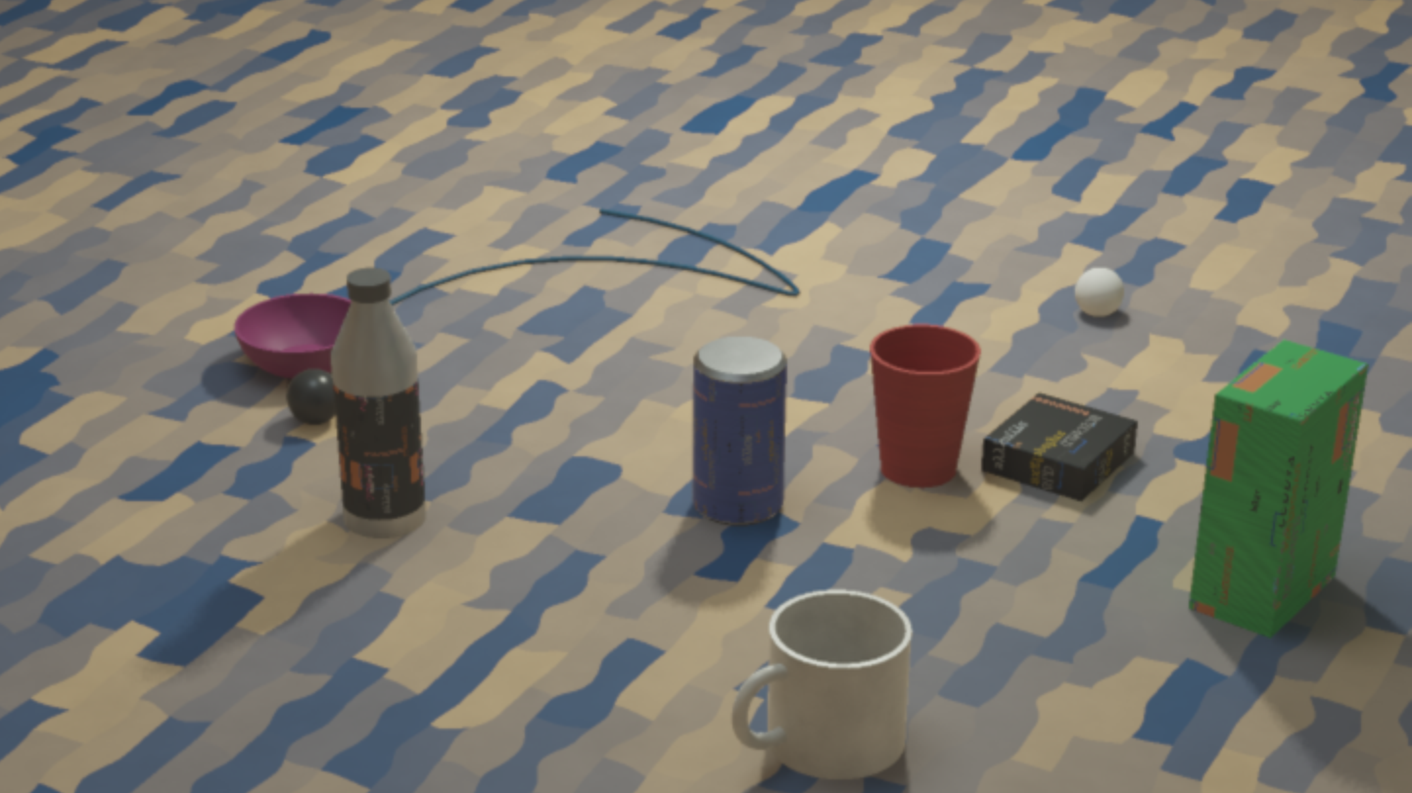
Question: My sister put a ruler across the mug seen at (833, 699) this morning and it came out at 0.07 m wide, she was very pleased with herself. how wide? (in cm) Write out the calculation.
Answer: Actual size ≈ 7.0 cm (from the question)
No estimate is needed, so the answer is 7.0 cm.
